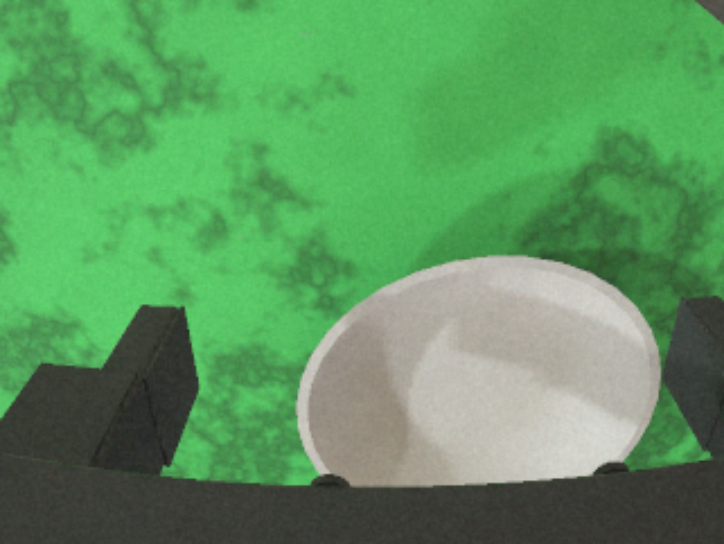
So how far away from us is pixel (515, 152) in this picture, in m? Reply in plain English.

The depth is 0.158 metres.

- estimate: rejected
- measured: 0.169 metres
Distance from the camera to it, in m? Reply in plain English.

No need to estimate: it's 0.169 metres.

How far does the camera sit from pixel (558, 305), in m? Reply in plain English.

It's 0.185 metres away.

